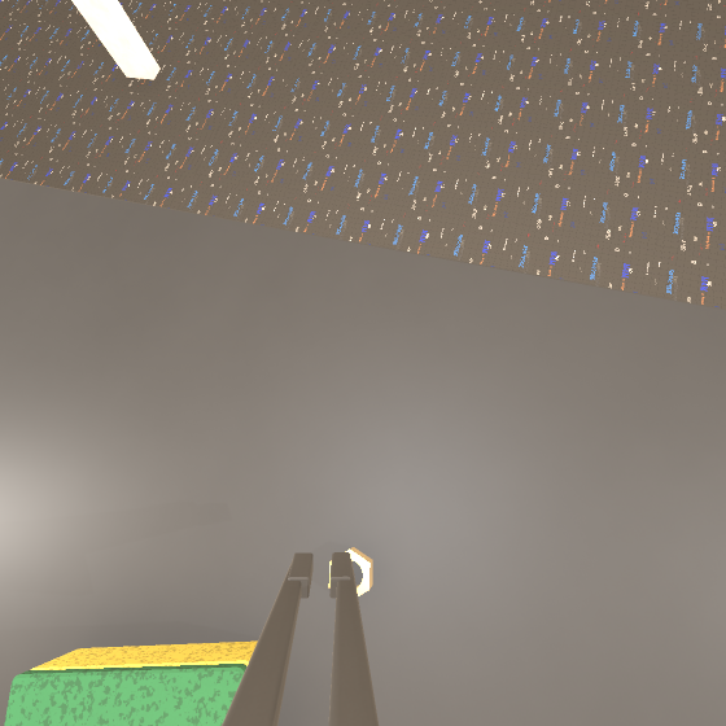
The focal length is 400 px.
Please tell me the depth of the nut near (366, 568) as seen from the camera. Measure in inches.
7.4 in
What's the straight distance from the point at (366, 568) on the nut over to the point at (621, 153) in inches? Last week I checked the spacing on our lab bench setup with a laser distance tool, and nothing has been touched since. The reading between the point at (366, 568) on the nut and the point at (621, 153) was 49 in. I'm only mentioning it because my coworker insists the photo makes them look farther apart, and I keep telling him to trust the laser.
49 in
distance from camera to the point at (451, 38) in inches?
49.3 in
